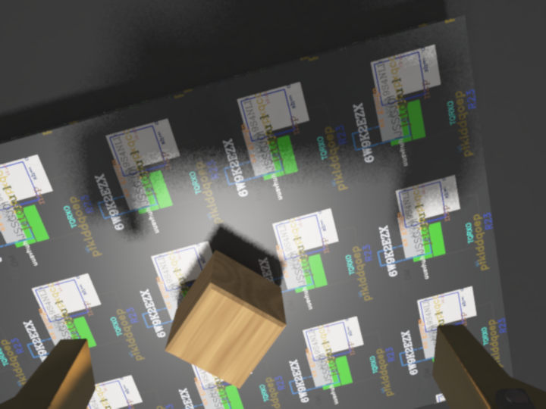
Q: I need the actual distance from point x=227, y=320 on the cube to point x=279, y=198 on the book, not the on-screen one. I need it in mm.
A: ~53 mm.
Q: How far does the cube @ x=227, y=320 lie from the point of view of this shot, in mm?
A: ~175 mm.
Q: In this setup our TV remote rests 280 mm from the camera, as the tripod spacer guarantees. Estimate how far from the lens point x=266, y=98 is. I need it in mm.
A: ~185 mm.
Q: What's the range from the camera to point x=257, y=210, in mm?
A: ~198 mm.
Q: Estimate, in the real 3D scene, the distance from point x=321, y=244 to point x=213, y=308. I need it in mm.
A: ~56 mm.
